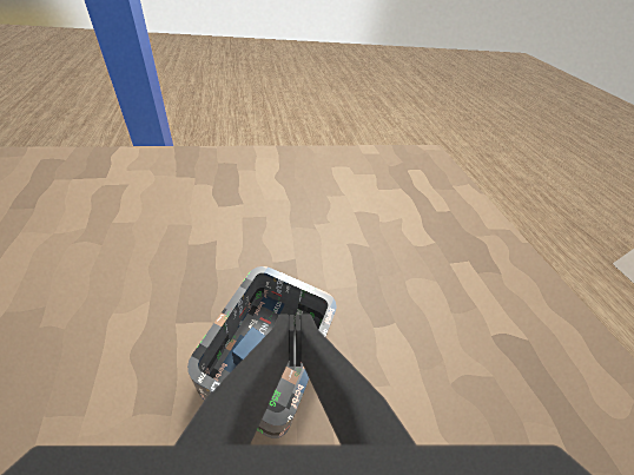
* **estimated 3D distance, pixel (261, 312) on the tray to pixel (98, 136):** 232.6 cm
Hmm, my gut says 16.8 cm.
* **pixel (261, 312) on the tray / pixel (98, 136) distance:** 232.6 cm
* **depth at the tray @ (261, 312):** 25.6 cm
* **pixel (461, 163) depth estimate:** 229.2 cm
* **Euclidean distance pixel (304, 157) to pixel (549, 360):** 34.7 cm
